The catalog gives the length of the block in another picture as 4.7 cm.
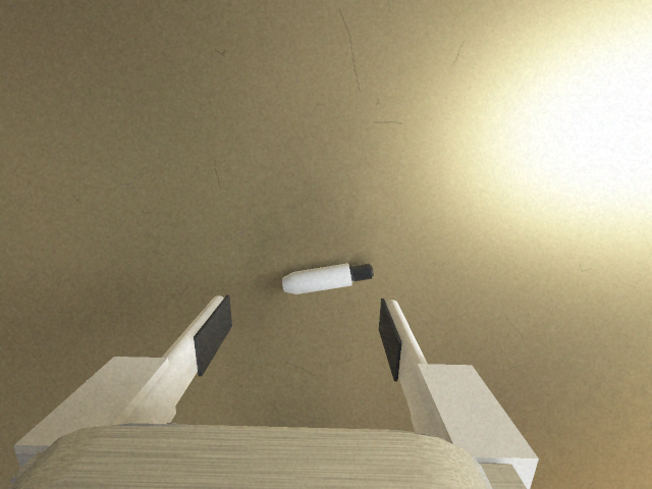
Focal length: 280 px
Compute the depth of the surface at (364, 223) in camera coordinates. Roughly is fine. 17 cm.
